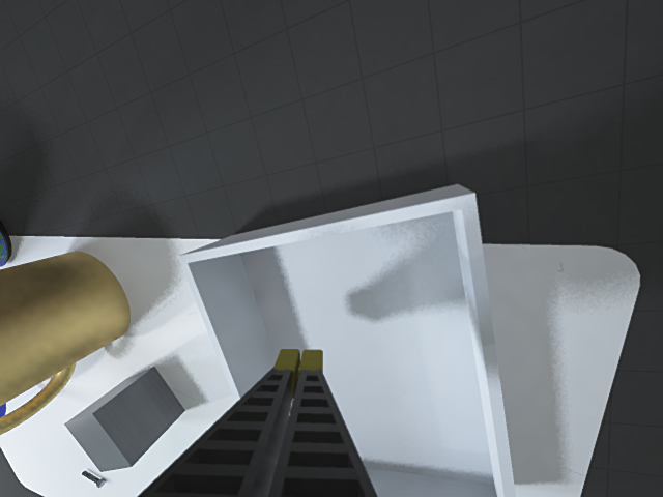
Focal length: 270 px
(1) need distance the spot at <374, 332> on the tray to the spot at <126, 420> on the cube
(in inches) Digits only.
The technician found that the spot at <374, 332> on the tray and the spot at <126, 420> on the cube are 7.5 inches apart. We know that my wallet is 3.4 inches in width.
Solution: 7.5
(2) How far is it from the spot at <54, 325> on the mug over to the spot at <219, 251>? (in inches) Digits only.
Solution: 5.5
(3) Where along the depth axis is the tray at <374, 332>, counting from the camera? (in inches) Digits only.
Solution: 5.6
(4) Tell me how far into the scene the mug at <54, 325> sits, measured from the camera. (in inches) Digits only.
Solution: 6.4
